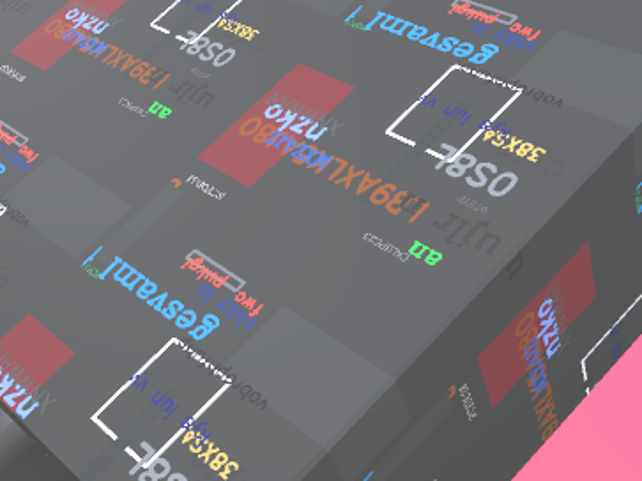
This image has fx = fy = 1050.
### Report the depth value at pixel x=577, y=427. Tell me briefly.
Along the camera's viewing axis, pixel x=577, y=427 is 287 mm out.

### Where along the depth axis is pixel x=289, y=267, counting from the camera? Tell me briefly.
The camera is separated from pixel x=289, y=267 by 198 mm.

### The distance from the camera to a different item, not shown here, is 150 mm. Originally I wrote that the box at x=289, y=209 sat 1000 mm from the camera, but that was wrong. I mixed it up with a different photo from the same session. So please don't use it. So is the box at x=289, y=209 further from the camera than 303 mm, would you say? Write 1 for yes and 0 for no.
0

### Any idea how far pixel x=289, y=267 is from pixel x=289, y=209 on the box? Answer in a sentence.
From pixel x=289, y=209 on the box to pixel x=289, y=267 it is 15 mm.

